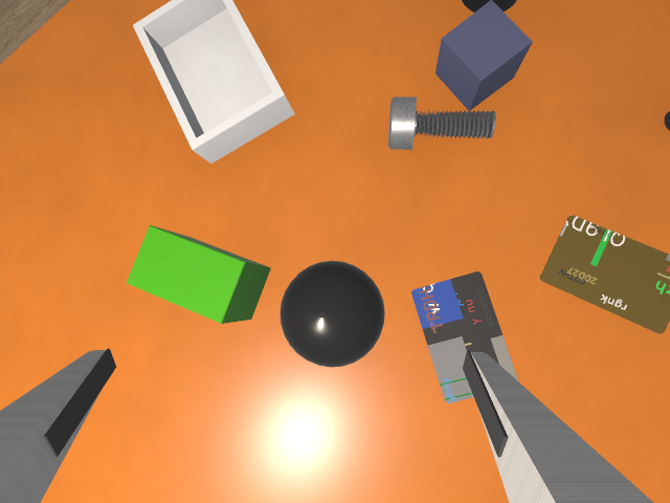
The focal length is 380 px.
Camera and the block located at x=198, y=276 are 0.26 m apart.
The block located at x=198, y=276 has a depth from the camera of 0.26 m.
